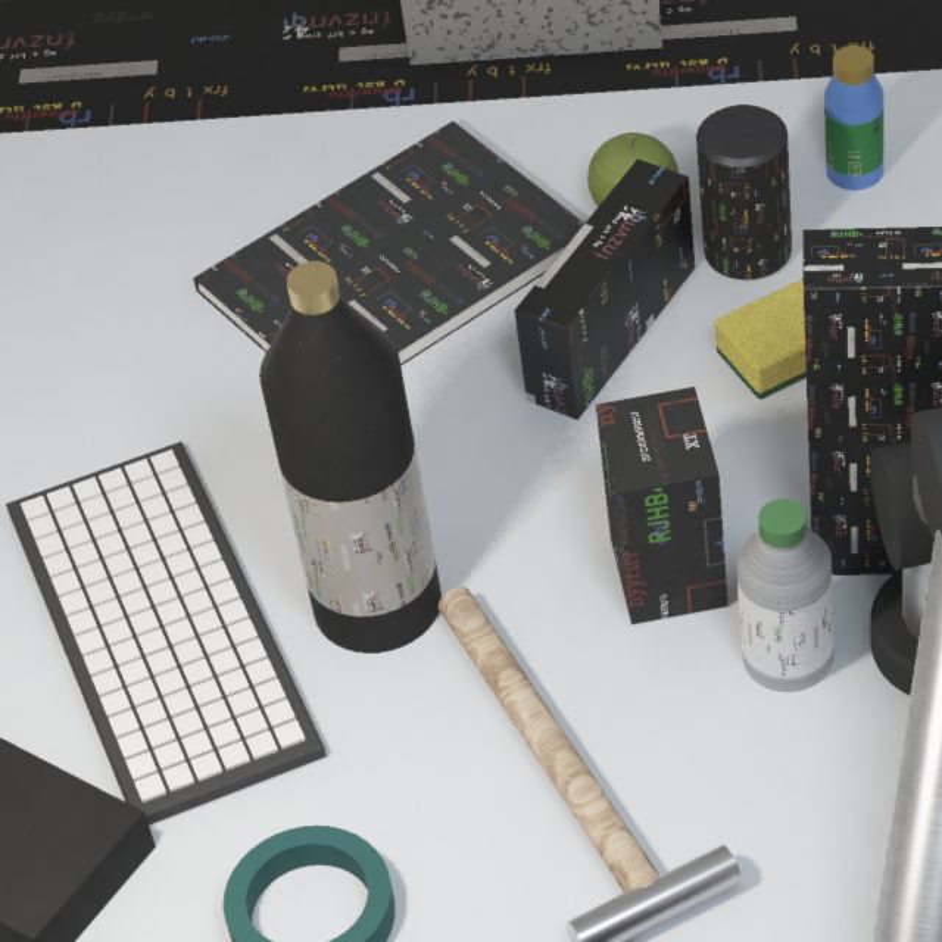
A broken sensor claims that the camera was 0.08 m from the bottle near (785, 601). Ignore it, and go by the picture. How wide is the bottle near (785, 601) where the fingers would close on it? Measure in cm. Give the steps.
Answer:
Distance from the camera ≈ 194.9 cm
Edges: (740, 598), (832, 592)
Size in pixels = √((832 − 740)² + (598 − 592)²) = 92 px
Focal length ≈ 3040 px
True size = distance from the camera × size in pixels ÷ focal length = 194.9 × 92 ÷ 3040 = 5.9 cm
